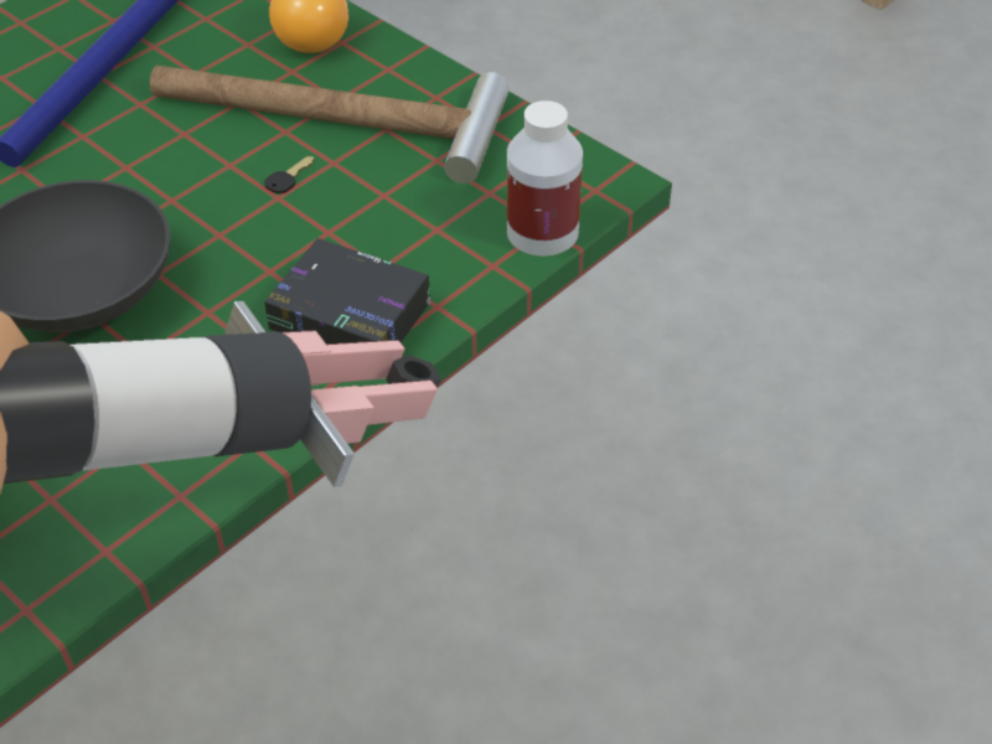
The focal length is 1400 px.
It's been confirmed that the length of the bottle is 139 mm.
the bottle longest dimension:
139 mm
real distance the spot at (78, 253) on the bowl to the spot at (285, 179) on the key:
201 mm
